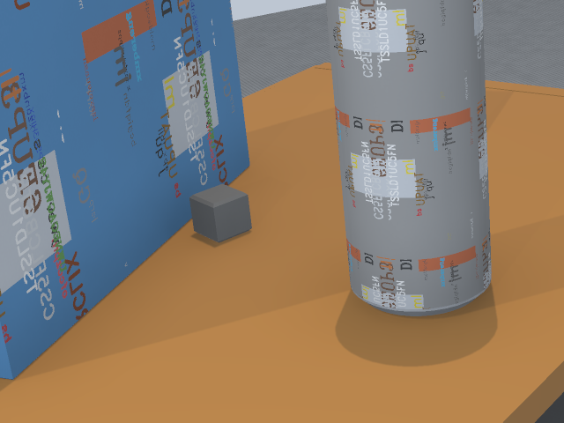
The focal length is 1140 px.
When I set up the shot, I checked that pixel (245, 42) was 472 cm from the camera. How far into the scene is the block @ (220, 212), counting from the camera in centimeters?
Roughly 48 cm.
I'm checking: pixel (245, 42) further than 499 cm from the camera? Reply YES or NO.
NO.
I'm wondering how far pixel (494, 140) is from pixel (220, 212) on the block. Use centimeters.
Roughly 16 cm.
